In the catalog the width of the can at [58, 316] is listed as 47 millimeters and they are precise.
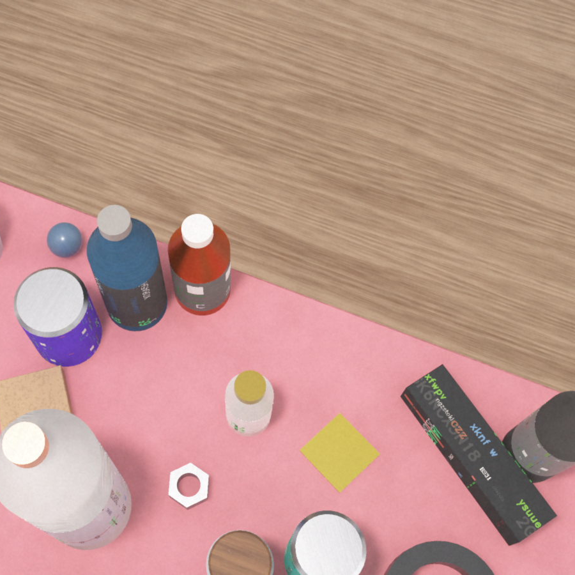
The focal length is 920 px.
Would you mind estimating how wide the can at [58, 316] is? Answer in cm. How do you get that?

Physical span ~ 4.7 cm (your figure)
Answer: 4.7 cm
